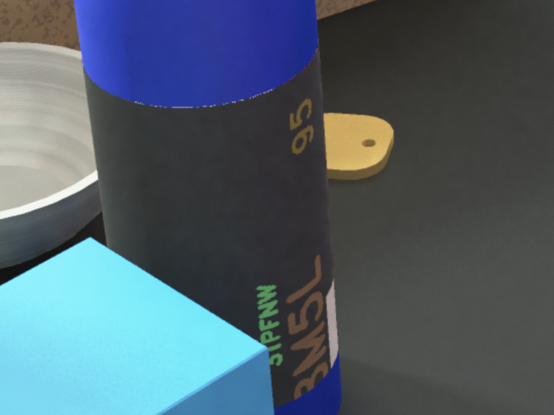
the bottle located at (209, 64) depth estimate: 39 cm
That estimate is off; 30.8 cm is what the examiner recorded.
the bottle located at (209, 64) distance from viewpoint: 30.8 cm
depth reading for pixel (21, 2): 44.1 cm
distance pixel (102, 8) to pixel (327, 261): 6.3 cm
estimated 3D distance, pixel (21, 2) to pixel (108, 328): 16 cm
